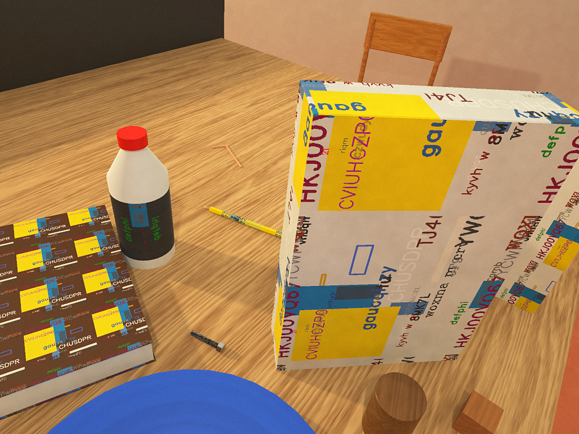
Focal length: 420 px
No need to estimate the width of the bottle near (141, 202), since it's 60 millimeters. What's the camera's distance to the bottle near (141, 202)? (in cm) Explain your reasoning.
Physical span ≈ 6.0 cm (your figure)
Edge pixels: (111, 202), (169, 191)
Apparent span = √((169 − 111)² + (202 − 191)²) = 59 px
Depth = focal length × physical span / apparent span = 420 × 6.0 / 59 = 42.7 cm
